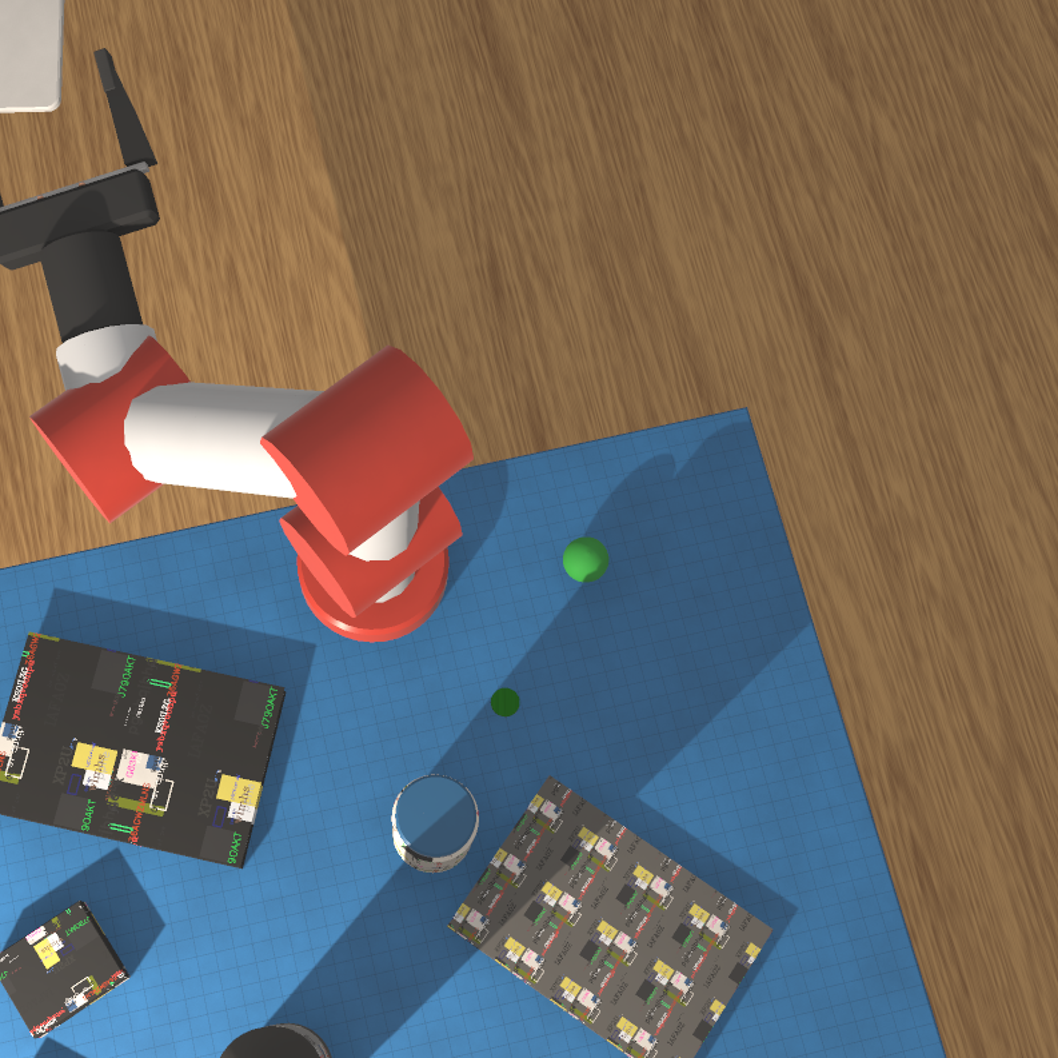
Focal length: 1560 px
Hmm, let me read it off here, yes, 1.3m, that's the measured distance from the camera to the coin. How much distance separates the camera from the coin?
The answer is 1.3m.
